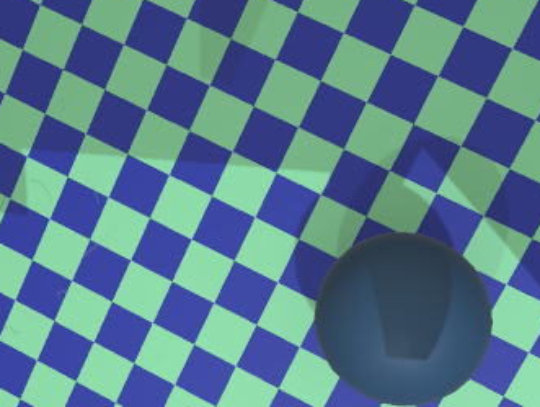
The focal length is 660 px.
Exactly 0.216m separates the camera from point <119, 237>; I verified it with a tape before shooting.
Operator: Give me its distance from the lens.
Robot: 0.216m
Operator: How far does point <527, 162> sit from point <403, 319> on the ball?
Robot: 0.073m
